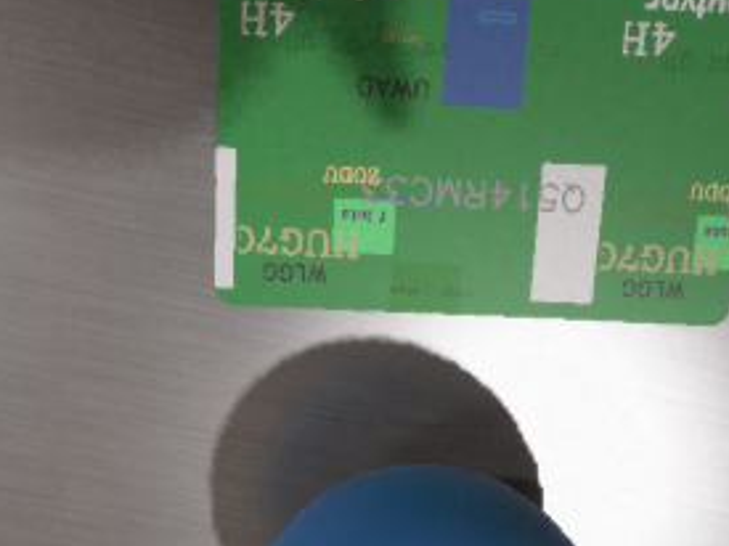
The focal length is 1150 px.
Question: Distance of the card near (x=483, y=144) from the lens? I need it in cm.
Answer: about 18.6 centimetres

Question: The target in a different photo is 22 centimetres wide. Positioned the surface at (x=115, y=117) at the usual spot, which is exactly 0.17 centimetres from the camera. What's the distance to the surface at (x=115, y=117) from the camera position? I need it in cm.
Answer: It looks closer to 18.4 centimetres, so I'd double-check that 0.17 centimetres.

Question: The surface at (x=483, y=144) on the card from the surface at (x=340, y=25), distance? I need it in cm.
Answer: about 2.9 centimetres

